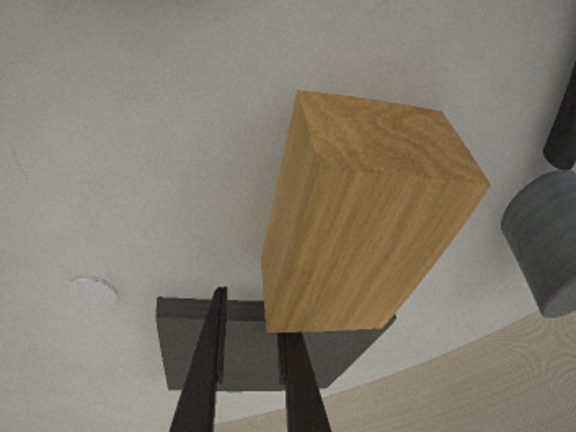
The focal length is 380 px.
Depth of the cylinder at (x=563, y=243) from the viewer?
Roughly 101 millimetres.
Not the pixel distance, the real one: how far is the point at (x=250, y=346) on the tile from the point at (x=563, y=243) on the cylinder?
Roughly 136 millimetres.
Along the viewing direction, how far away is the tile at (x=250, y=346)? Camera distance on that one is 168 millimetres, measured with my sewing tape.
168 millimetres.
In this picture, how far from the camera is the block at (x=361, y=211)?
Roughly 76 millimetres.
